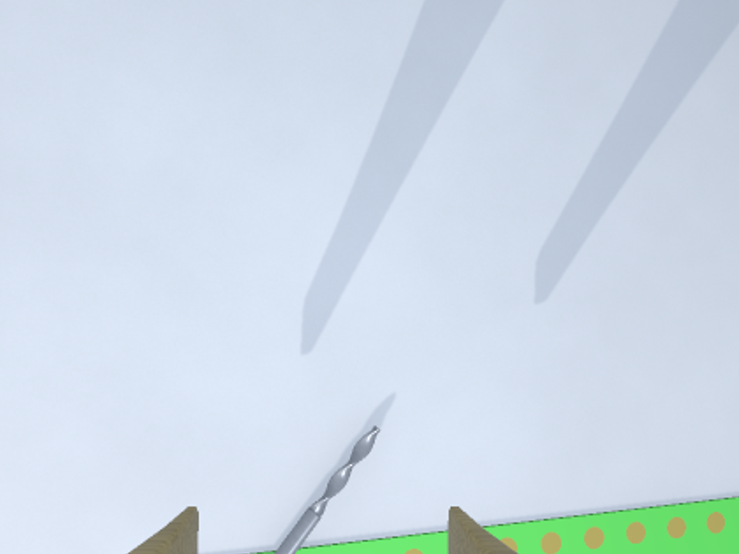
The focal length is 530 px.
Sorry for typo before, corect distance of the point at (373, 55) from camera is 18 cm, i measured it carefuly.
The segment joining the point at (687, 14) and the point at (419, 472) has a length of 19.2 cm.
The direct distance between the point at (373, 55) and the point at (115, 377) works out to 13.1 cm.
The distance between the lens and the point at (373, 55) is 18 cm.
